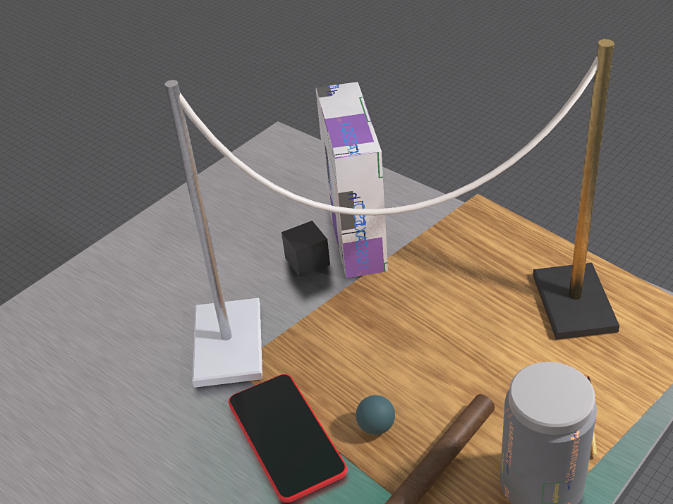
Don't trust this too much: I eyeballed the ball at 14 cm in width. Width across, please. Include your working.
Depth ≈ 101.3 cm
Opposite edges: (355, 414), (394, 414)
Size in pixels = 394 - 355 = 39 px
Focal length ≈ 950 px
Physical size = depth · size in pixels / focal length = 101.3 · 39 / 950 = 4.2 cm
